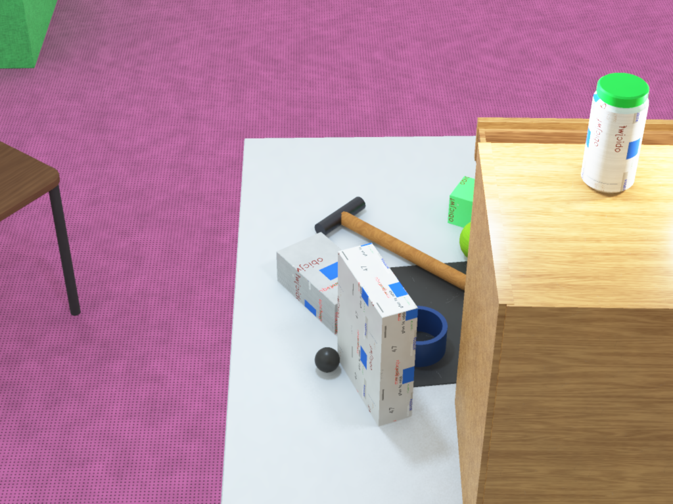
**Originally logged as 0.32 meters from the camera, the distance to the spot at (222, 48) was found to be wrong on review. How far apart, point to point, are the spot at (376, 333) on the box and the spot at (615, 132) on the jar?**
Measured in 3D, the distance from the spot at (376, 333) on the box to the spot at (615, 132) on the jar is 0.48 meters.

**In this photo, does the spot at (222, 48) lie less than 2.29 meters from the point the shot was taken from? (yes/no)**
No.

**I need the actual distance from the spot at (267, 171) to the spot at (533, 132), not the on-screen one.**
In the real scene, the spot at (267, 171) and the spot at (533, 132) are separated by 0.68 meters, point to point.

